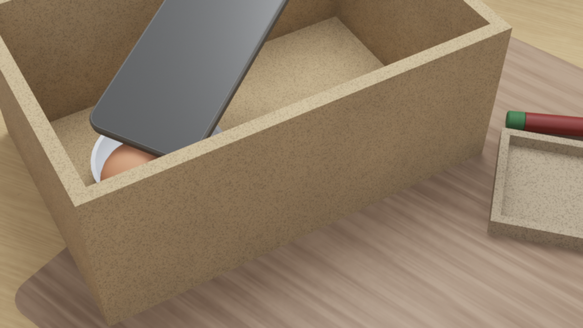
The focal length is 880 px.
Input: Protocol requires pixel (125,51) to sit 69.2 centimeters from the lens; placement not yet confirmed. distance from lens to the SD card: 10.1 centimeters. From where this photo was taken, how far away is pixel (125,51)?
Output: 67 centimeters
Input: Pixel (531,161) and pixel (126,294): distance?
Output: 31.1 centimeters
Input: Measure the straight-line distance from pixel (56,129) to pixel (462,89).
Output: 30.6 centimeters
